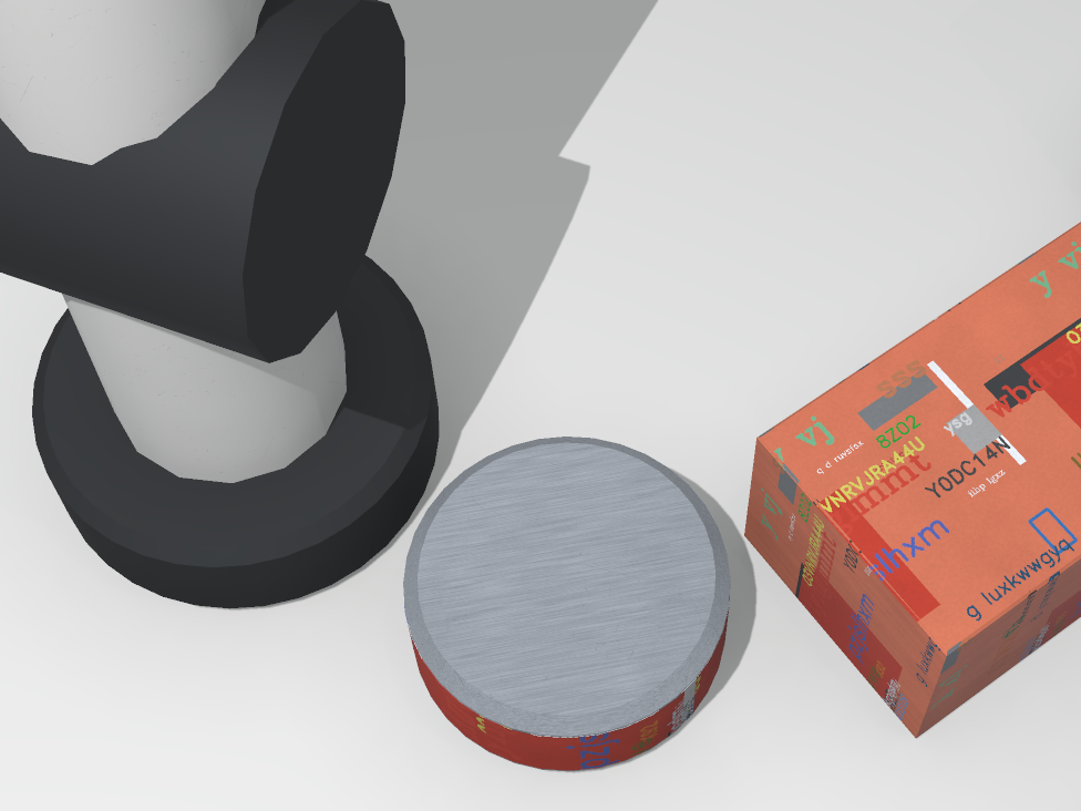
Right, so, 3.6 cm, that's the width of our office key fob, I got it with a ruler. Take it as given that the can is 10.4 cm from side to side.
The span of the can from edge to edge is 10.4 cm.
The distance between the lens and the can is 66.3 cm.
